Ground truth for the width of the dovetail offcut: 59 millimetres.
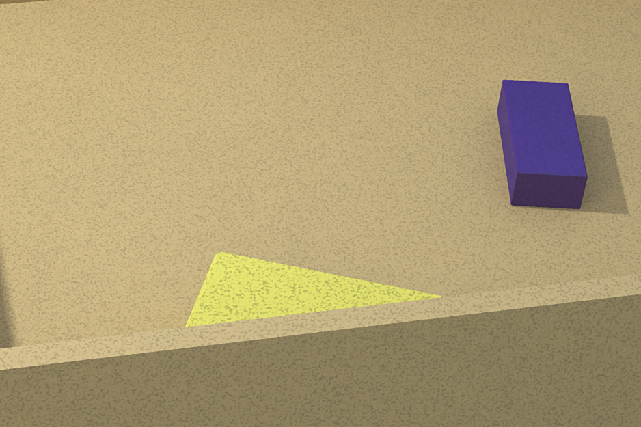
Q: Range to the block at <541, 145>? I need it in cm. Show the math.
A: True size ~ 3.4 cm
Opposite edges: (503, 150), (579, 138)
Size in pixels = sqrt((579 - 503)**2 + (150 - 138)**2) = 77 px
Focal length ~ 1660 px
Depth = focal length * true size / size in pixels = 1660 * 3.4 / 77 = 73.3 cm
